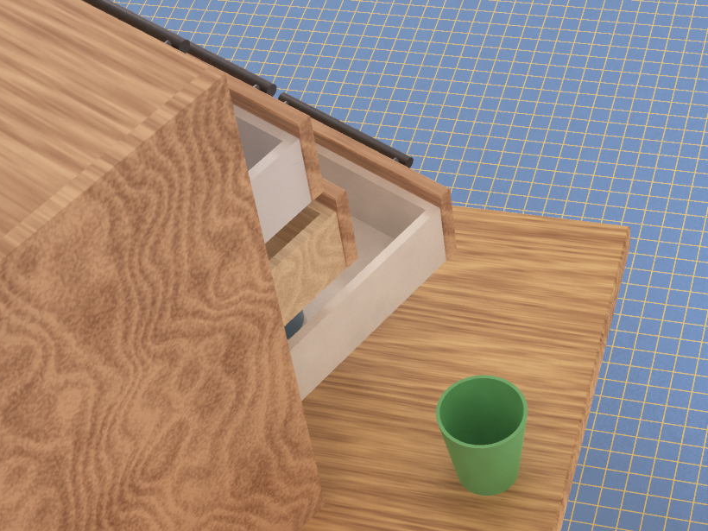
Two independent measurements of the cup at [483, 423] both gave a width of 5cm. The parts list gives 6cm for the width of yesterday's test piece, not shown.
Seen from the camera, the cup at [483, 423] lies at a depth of 106cm.
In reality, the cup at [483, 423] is 5cm wide.
